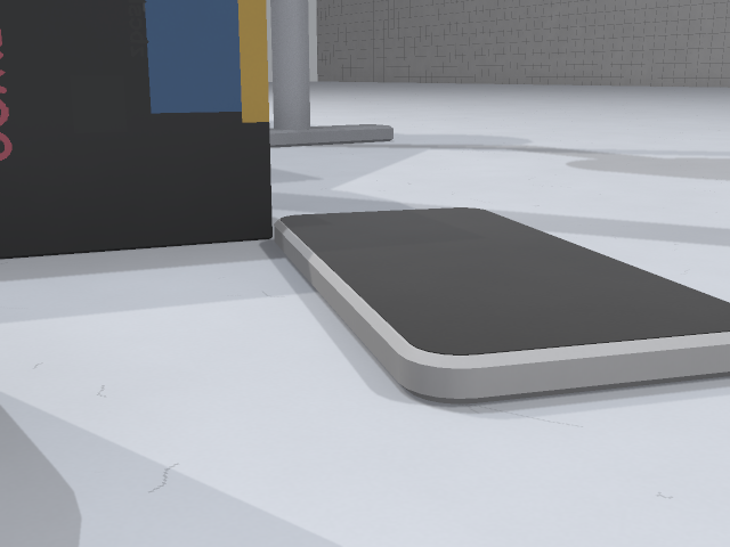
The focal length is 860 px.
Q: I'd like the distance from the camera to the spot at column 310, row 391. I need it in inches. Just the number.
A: 5.7
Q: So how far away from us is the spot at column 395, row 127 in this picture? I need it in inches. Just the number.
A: 33.1
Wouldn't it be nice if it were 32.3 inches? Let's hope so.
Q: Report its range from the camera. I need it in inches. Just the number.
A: 33.1
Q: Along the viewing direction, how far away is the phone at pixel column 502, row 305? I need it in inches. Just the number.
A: 6.5
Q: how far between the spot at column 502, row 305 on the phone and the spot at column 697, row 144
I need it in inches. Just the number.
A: 20.7
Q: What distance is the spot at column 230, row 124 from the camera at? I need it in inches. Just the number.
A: 10.3
